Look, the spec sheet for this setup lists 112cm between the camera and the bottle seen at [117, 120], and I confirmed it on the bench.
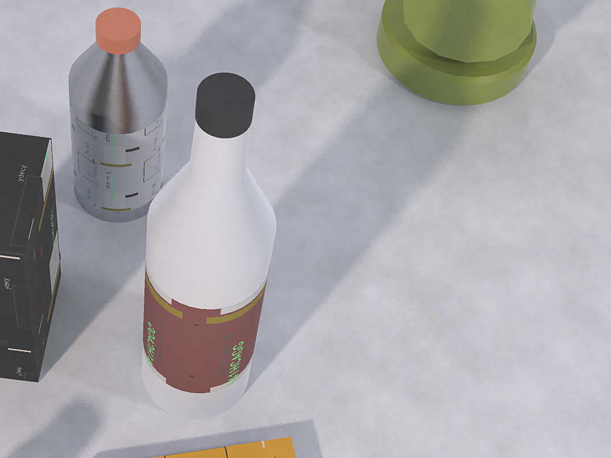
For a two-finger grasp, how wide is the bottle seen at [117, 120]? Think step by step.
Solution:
Depth ≈ 112.0 cm (from the question)
Endpoints: (70, 114), (165, 114)
Size in pixels = 165 - 70 = 95 px
Focal length ≈ 1240 px
True size = depth · size in pixels / focal length = 112.0 · 95 / 1240 = 8.6 cm
